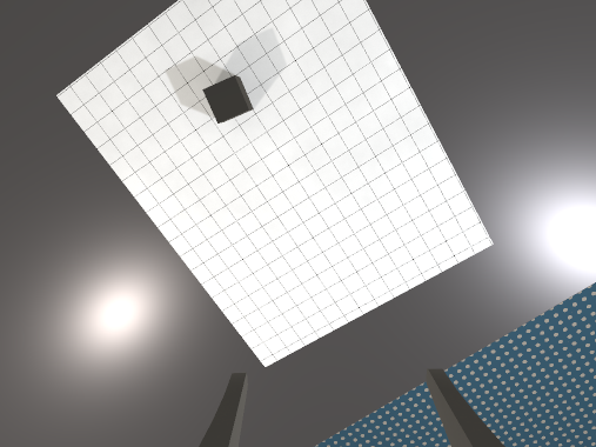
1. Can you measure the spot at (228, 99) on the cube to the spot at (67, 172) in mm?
~197 millimeters
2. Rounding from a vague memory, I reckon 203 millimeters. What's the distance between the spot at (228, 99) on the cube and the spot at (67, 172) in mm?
~197 millimeters
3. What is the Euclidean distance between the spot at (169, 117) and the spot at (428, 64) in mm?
~258 millimeters
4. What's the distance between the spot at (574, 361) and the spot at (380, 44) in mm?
~1360 millimeters
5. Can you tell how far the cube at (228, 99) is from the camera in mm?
~388 millimeters
